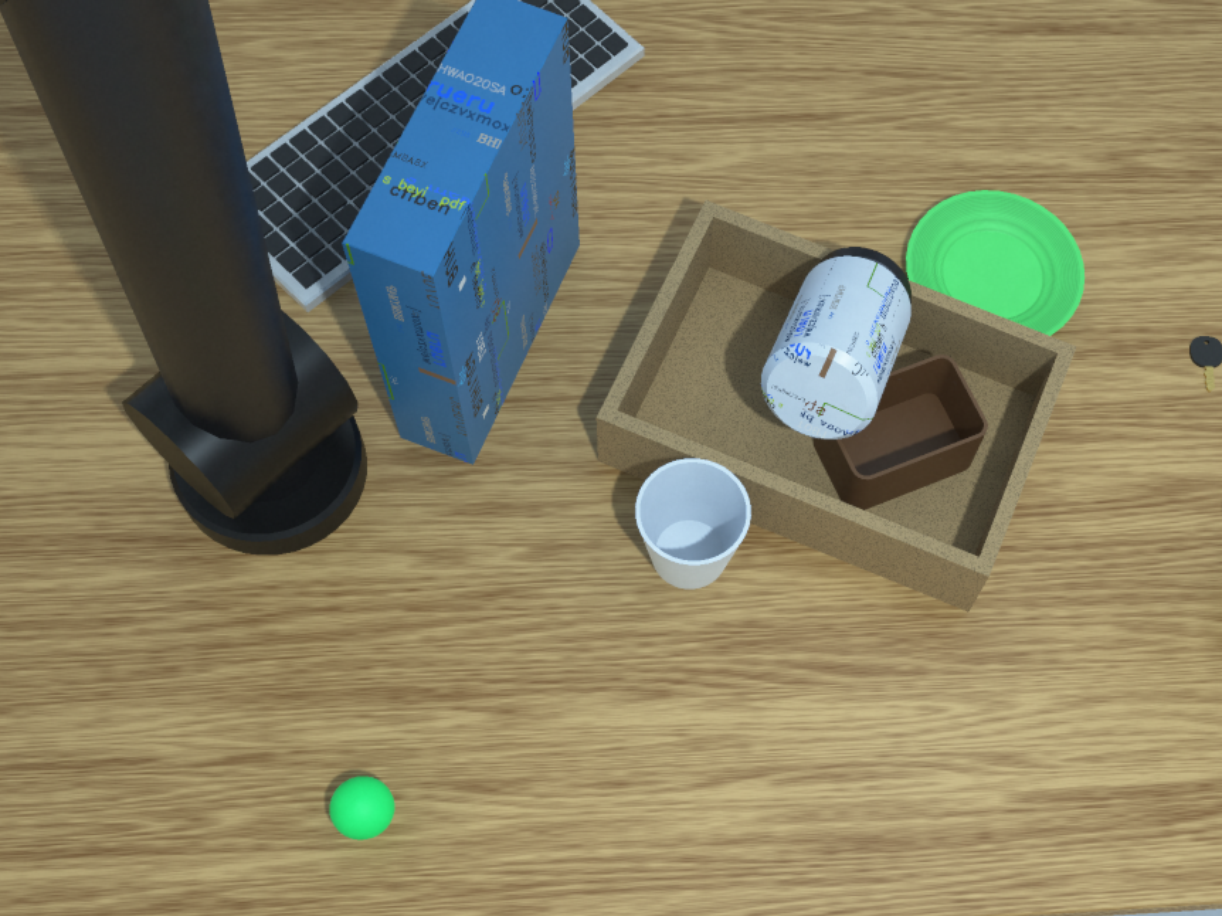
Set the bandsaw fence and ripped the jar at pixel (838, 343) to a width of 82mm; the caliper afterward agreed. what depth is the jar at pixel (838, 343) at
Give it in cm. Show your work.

Real span = 8.2 cm, as given
Opposite edges: (787, 317), (892, 367)
Span in the image = sqrt((892 - 787)^2 + (367 - 317)^2) = 116 px
Focal length ≈ 1650 px
Distance = focal length * real span / span in the image = 1650 * 8.2 / 116 = 116.6 cm
